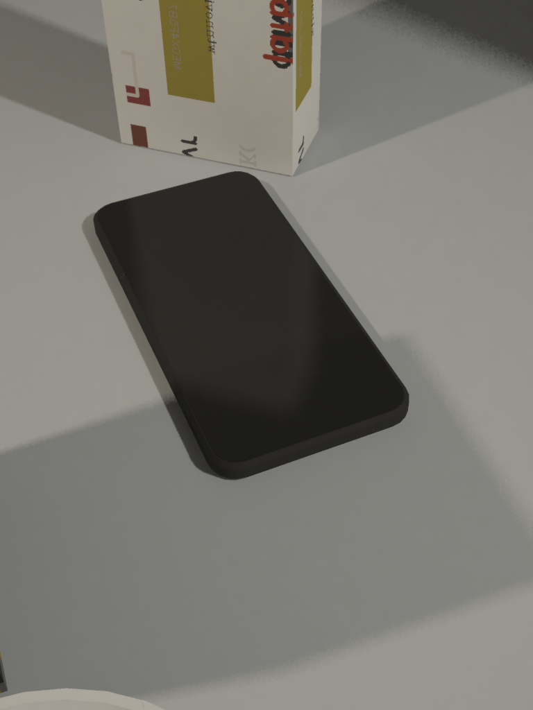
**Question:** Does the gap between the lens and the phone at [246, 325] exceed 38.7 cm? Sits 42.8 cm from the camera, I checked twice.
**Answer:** Yes.

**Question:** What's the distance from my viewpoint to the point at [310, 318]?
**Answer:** 43 cm.

